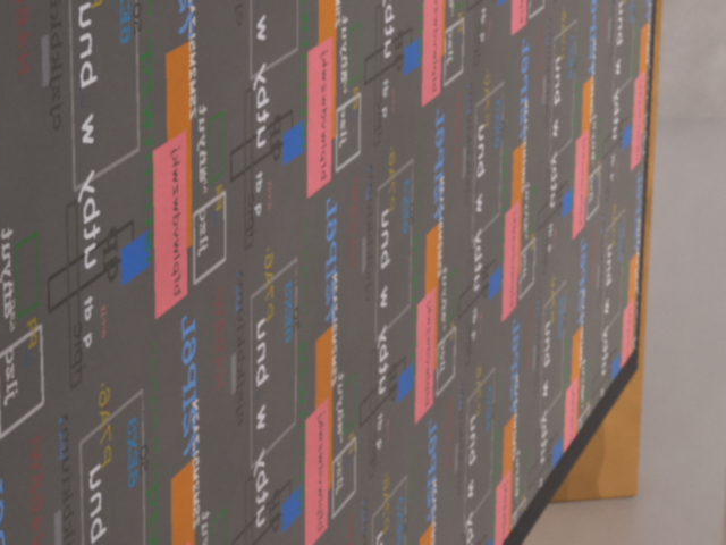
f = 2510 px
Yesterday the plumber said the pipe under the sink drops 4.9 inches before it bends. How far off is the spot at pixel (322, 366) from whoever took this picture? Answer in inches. roughly 21.4 inches
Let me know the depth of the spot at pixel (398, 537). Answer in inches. roughly 24.2 inches
